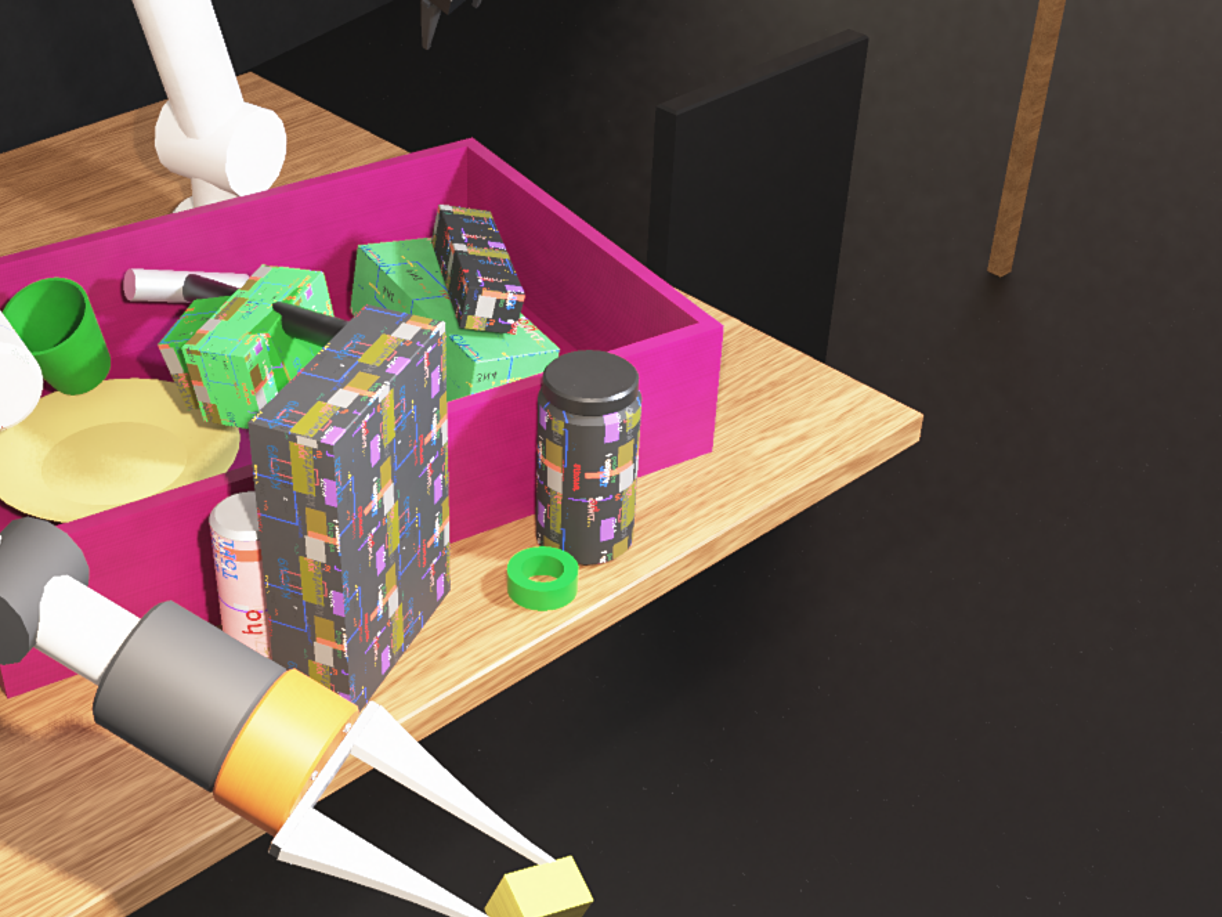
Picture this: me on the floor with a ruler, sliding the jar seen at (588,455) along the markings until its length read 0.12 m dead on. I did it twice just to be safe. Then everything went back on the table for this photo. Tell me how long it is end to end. 0.12 m
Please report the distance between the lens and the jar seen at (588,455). About 0.94 m
